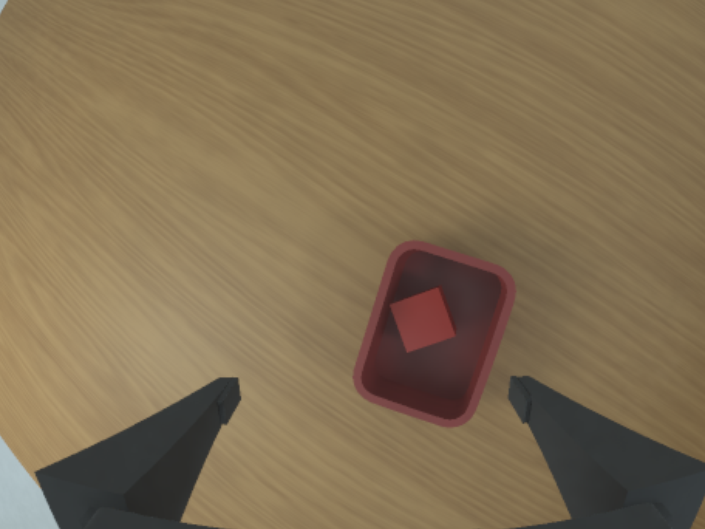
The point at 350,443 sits 38.2 cm from the camera.
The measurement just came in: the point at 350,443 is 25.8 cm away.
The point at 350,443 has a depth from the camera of 25.8 cm.
